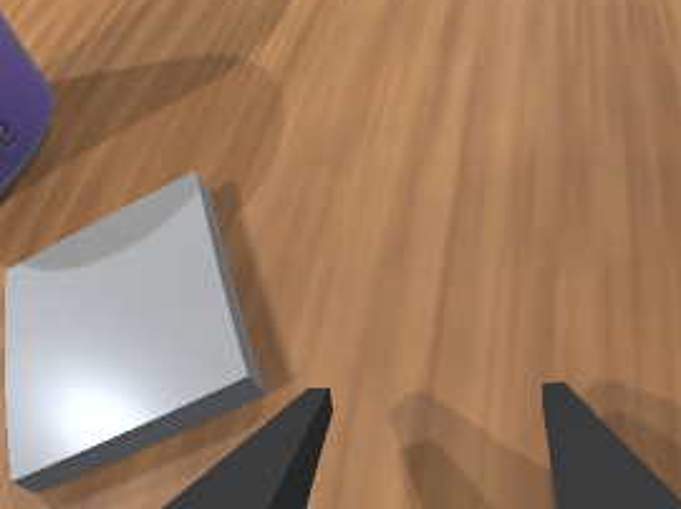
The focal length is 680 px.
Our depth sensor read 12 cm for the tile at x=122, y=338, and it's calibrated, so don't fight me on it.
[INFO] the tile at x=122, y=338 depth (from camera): 12 cm
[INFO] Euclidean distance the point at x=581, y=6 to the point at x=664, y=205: 6.2 cm
